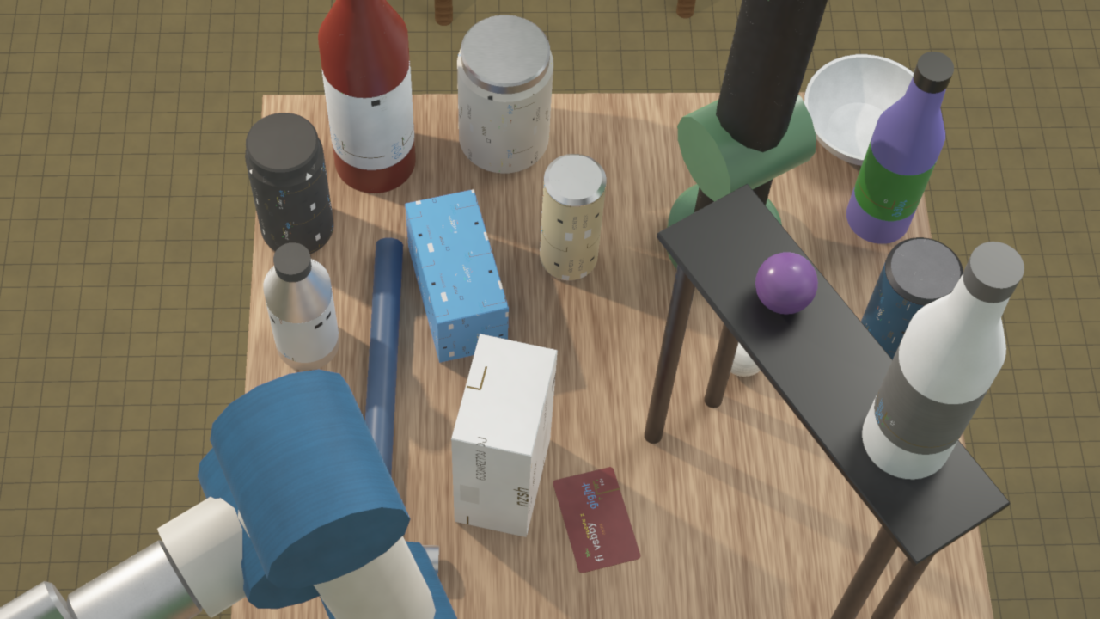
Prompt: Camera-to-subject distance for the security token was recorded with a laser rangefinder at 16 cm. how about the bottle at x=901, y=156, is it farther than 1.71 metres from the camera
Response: nope

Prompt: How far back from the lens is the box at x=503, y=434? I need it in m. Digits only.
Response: 1.29

